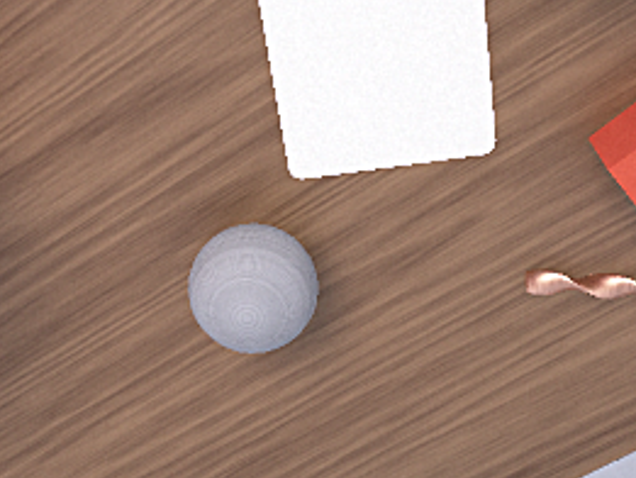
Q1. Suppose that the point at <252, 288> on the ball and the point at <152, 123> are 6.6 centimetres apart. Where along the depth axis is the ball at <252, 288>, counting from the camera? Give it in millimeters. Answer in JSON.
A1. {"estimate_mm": 313}

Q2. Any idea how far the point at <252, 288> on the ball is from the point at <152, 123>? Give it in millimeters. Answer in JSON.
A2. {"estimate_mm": 66}

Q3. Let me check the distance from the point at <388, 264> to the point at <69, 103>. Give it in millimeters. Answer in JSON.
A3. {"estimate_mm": 118}

